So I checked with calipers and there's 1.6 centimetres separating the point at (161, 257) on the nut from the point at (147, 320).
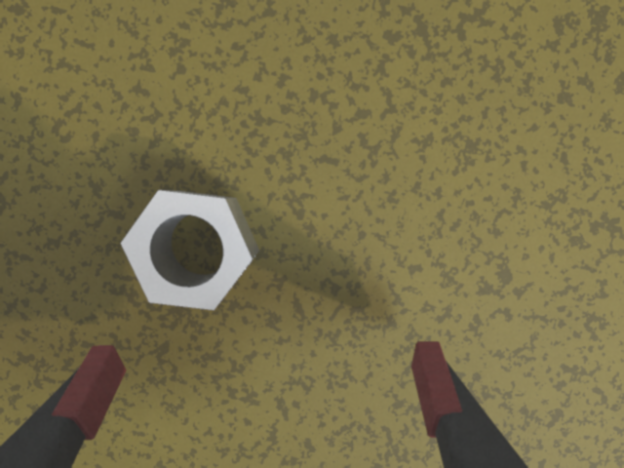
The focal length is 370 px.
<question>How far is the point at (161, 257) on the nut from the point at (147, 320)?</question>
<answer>1.6 centimetres</answer>
